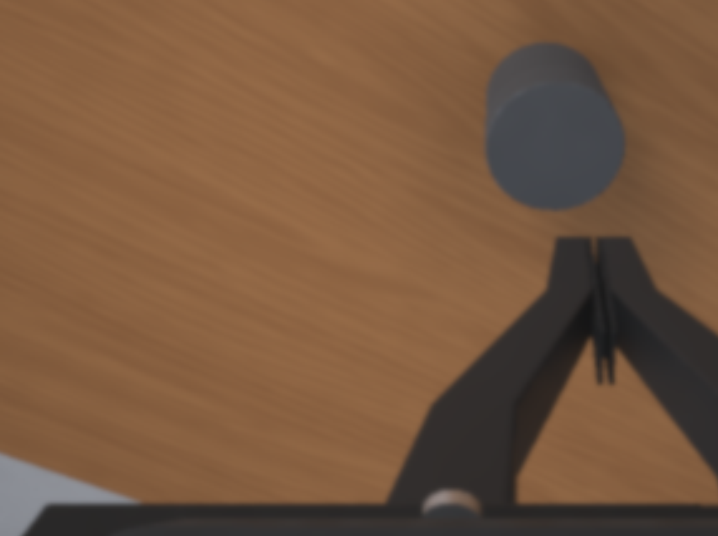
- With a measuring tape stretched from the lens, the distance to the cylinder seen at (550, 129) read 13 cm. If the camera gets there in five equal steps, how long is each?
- 2.6 cm
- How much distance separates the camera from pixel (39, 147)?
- 18.7 cm
